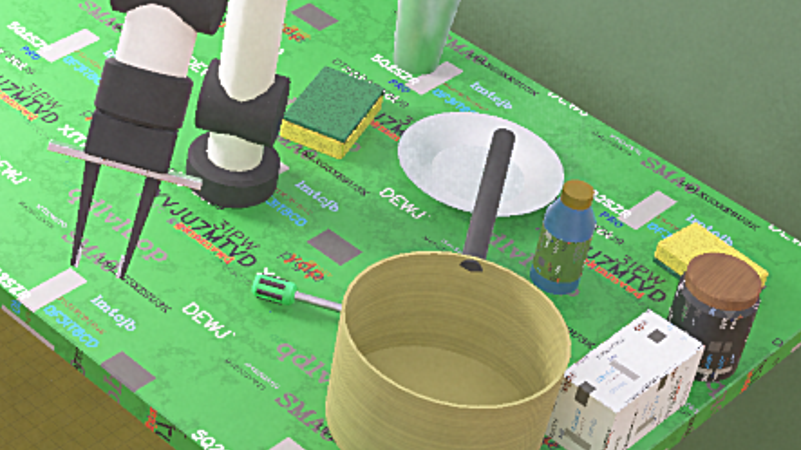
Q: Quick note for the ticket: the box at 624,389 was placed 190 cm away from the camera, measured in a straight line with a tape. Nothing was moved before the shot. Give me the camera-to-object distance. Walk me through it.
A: Distance from the camera = 190.0 cm (given)
So the depth is 190.0 cm.
